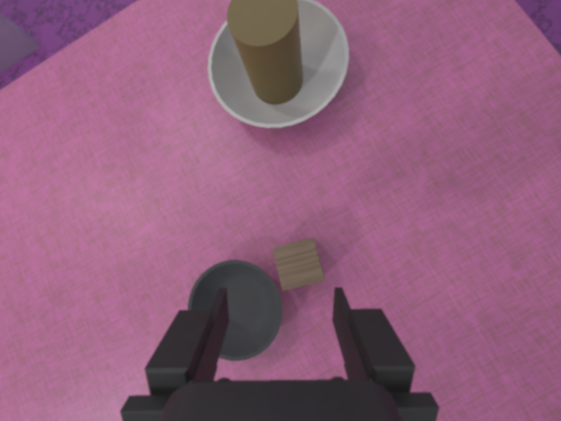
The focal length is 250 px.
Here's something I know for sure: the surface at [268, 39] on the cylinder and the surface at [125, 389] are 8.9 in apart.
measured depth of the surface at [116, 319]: 6.8 in.
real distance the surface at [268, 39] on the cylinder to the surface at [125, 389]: 8.9 in.
